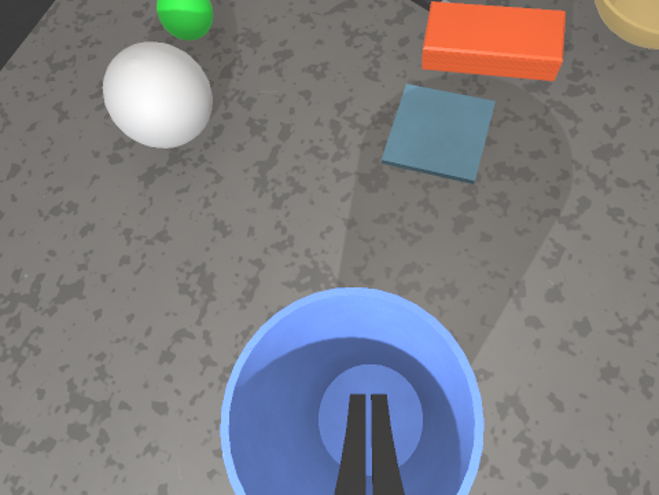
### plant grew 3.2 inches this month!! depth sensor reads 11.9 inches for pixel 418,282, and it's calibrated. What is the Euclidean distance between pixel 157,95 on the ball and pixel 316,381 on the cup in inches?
7.8

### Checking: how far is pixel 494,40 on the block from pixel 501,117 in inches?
2.1

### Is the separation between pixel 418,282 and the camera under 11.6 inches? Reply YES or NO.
NO.

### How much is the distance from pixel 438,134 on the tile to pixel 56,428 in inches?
12.1

